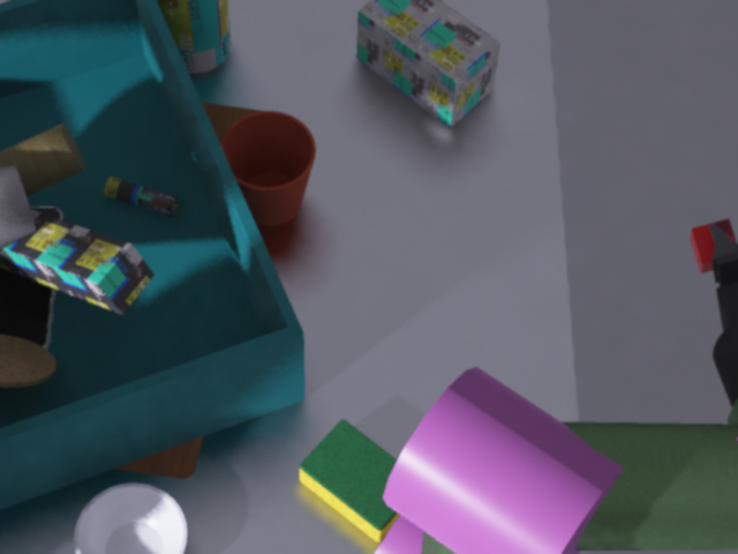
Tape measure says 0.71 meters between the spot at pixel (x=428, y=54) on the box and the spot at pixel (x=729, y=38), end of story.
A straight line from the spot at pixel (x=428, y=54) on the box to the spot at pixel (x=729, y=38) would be 0.71 meters long.
